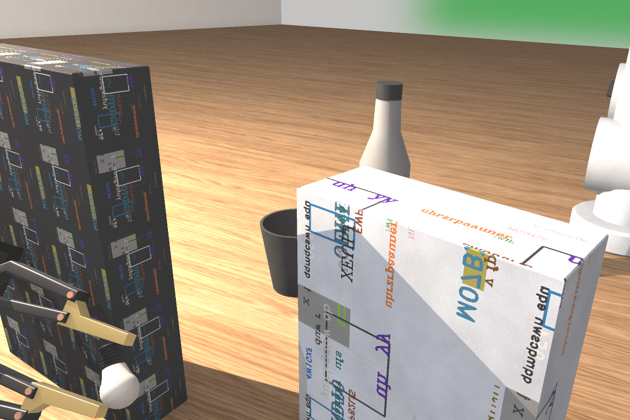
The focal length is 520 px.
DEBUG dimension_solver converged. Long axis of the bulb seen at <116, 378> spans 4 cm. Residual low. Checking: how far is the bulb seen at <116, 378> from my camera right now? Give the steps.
Physical span ~ 4.0 cm, as given
Opposite edges: (117, 343), (120, 408)
Apparent span = sqrt((120 - 117)**2 + (408 - 343)**2) = 65 px
Distance from the camera = focal length * physical span / apparent span = 520 * 4.0 / 65 = 32.0 cm
